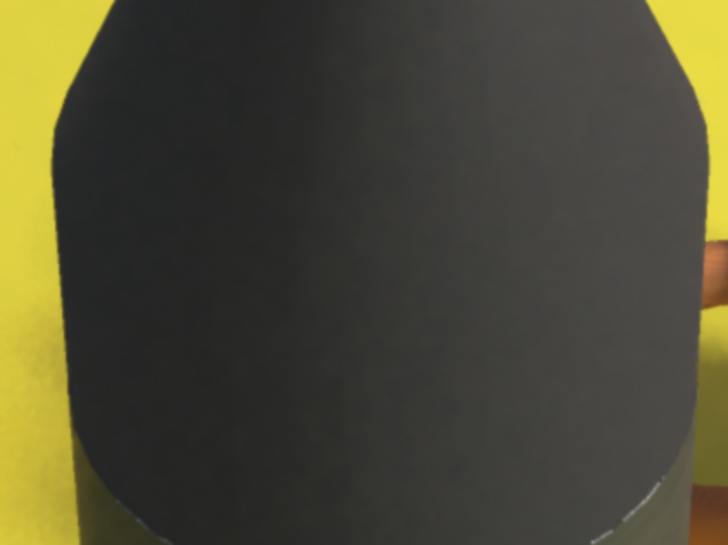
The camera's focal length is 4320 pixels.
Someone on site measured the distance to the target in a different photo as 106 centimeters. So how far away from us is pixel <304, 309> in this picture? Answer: 46.9 centimeters
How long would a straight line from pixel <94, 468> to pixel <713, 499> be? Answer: 18.8 centimeters
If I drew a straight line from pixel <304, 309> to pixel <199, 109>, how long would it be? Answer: 2.5 centimeters
